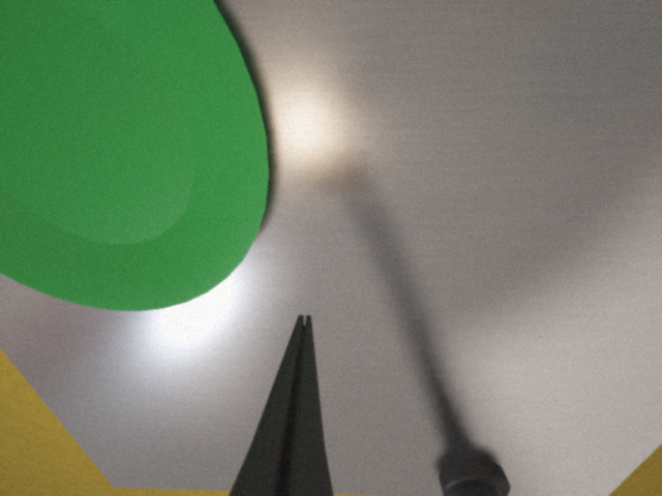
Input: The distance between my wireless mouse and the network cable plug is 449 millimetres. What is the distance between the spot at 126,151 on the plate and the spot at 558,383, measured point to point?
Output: approximately 452 millimetres
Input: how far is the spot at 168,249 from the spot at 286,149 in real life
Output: approximately 125 millimetres
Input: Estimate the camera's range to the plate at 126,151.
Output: approximately 186 millimetres
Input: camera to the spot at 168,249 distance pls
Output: approximately 217 millimetres
